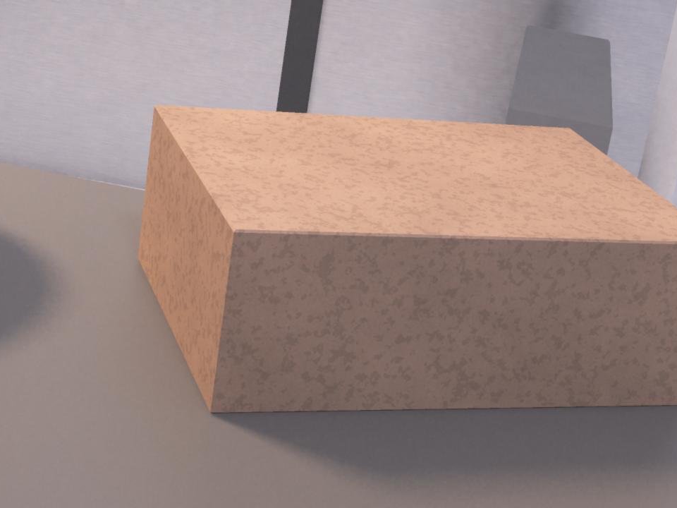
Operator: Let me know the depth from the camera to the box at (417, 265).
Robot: 526 millimetres.
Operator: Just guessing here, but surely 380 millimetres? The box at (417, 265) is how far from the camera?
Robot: 526 millimetres.
